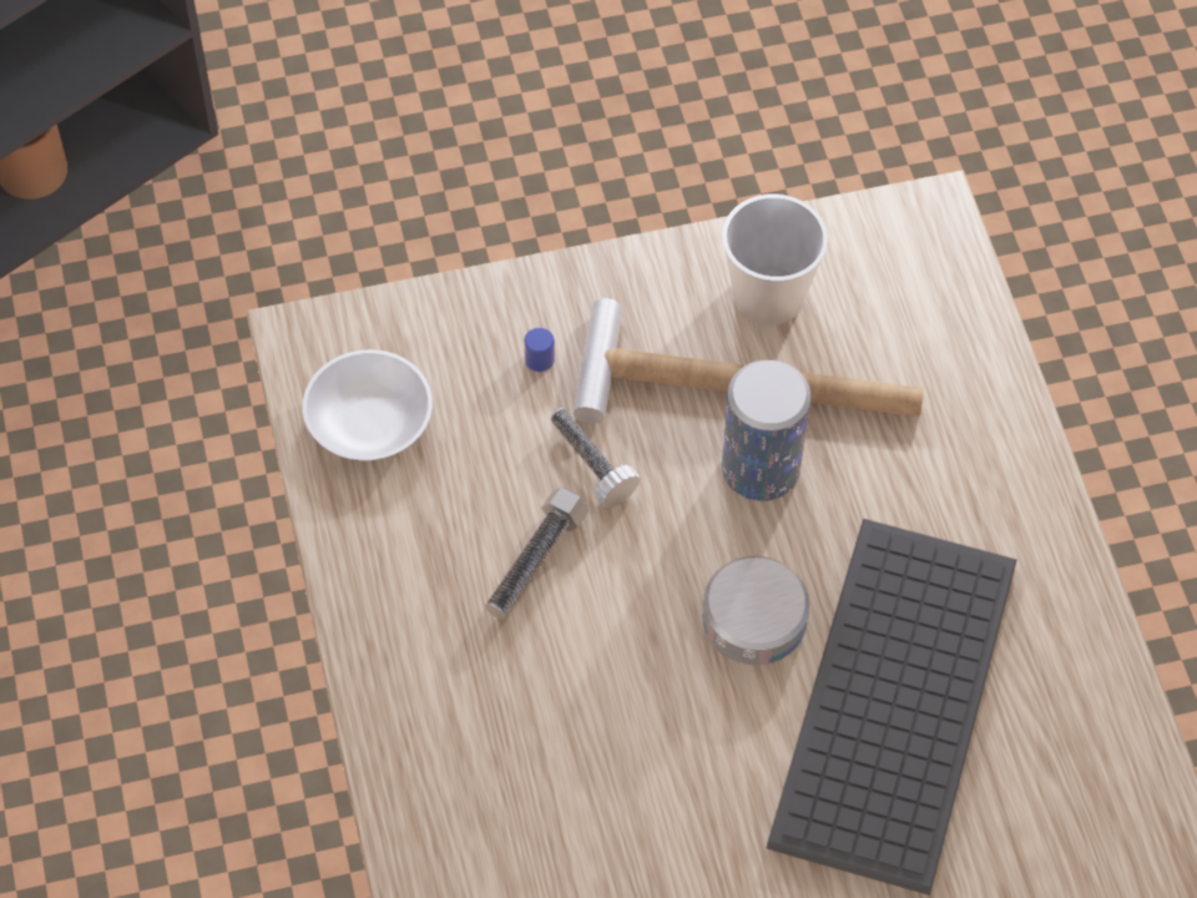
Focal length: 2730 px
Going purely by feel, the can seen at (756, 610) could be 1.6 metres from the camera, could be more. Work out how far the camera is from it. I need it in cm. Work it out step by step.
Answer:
Actual size ~ 8.4 cm
Endpoints: (702, 610), (808, 610)
Apparent size = 808 - 702 = 106 px
Distance = focal length * actual size / apparent size = 2730 * 8.4 / 106 = 216.3 cm
